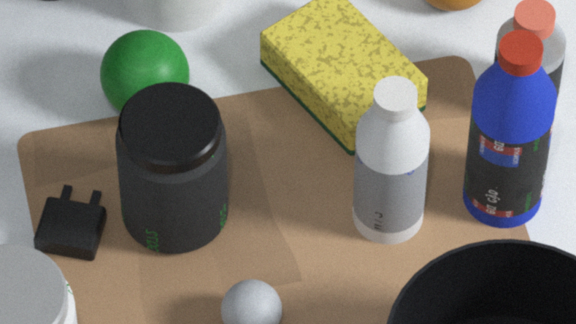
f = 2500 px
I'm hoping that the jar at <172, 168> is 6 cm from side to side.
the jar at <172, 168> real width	8 cm
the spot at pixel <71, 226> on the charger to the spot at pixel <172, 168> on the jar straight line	12 cm
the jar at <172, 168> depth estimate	171 cm
